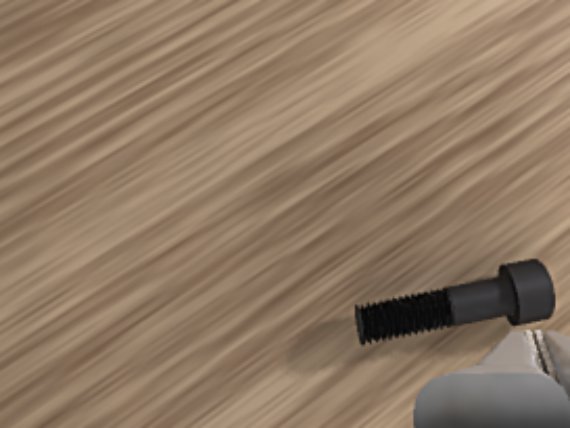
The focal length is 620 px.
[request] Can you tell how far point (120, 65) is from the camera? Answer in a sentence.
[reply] In camera coordinates, point (120, 65) has a depth of 19.5cm.
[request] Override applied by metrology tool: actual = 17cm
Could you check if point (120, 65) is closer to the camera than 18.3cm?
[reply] Yes
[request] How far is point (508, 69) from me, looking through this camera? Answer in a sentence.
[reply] Point (508, 69) sits 16.7cm from the camera.
